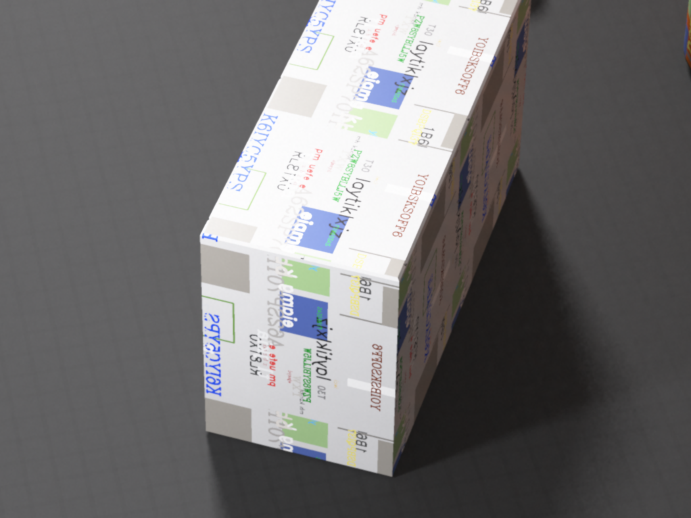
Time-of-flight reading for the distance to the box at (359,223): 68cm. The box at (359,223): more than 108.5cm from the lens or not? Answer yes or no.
No
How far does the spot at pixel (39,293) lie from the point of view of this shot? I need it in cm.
75.7
